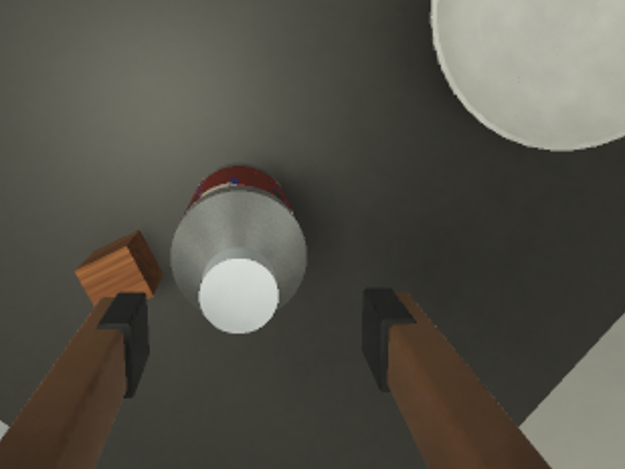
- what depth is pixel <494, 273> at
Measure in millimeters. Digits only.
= 349
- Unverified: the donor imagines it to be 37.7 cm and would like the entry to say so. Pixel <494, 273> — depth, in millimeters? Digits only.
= 349
